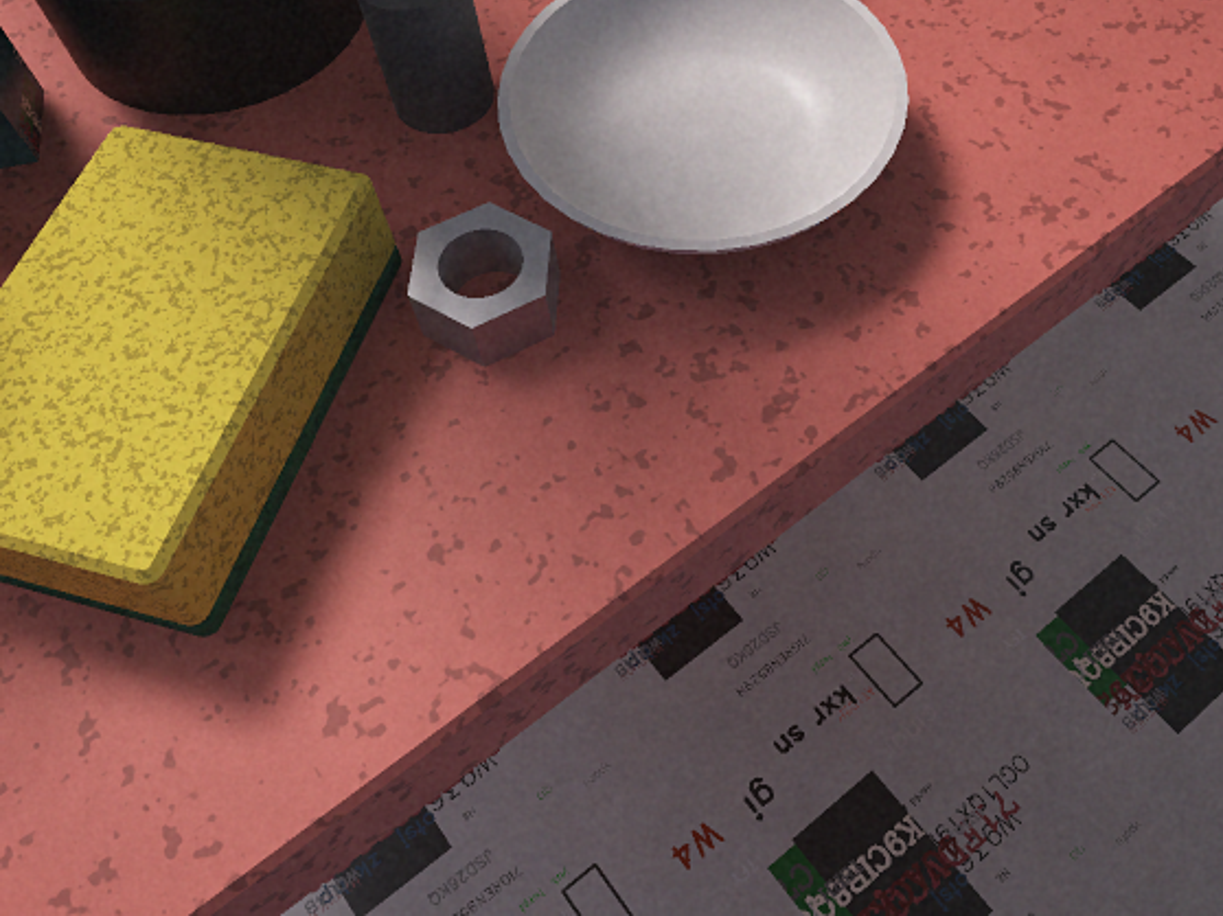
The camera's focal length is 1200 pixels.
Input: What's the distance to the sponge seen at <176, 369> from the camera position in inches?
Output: 9.8 in
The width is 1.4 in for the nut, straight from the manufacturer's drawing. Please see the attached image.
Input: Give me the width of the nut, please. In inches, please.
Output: 1.4 in
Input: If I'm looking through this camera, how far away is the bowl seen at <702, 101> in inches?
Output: 12.7 in
